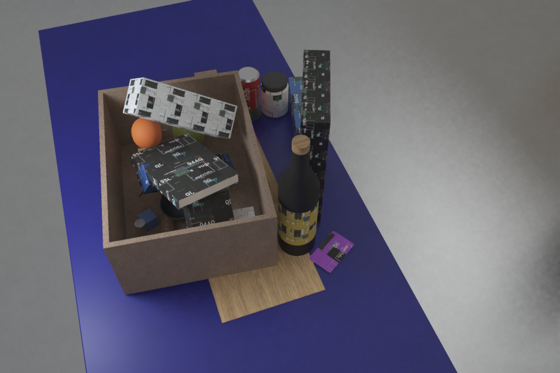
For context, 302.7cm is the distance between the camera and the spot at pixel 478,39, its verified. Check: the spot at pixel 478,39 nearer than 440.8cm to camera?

yes

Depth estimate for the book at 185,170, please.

108.4cm

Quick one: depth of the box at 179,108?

107.3cm

